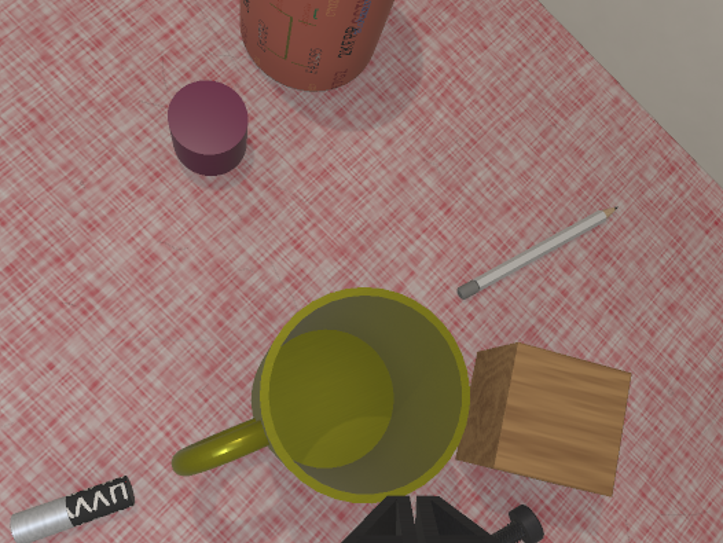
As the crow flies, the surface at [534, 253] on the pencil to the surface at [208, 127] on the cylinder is 0.181 meters.
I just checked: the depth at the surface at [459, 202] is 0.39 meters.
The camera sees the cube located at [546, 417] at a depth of 0.316 meters.
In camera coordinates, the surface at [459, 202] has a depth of 0.39 meters.
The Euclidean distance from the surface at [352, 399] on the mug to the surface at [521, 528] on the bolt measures 0.105 meters.
